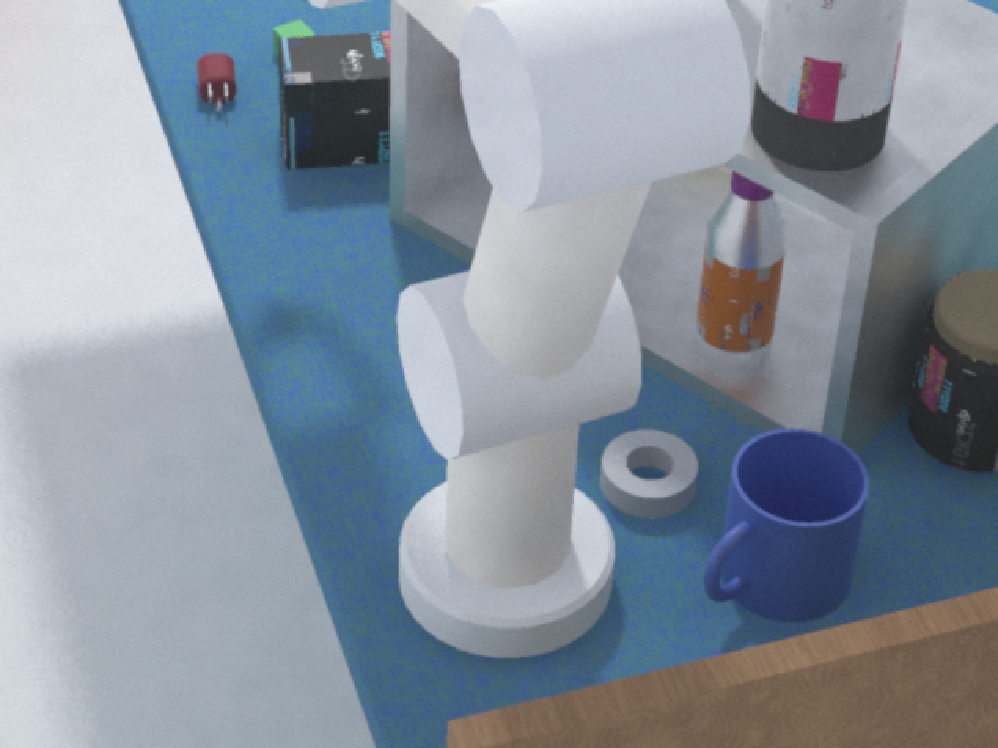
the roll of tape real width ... 0.06 m.
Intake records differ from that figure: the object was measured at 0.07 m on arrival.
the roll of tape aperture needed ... 0.07 m.
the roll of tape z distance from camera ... 1.66 m.
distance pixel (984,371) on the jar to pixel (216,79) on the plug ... 0.75 m.
